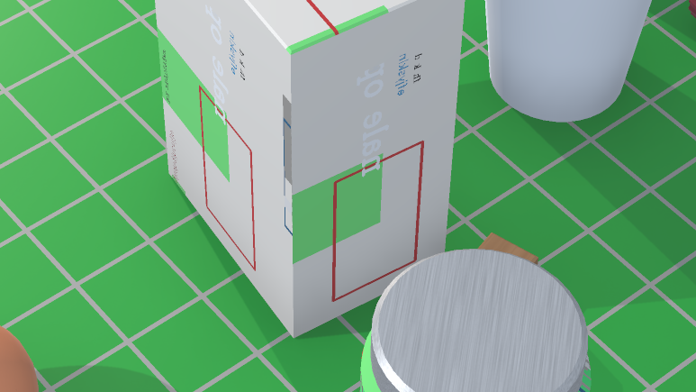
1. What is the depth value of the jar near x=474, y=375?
Close to 22.3 inches.
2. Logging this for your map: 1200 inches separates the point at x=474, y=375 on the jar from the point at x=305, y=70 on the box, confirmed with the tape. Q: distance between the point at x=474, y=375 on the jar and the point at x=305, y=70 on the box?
That 1200 inches doesn't fit this picture. I'd estimate 5 inches.
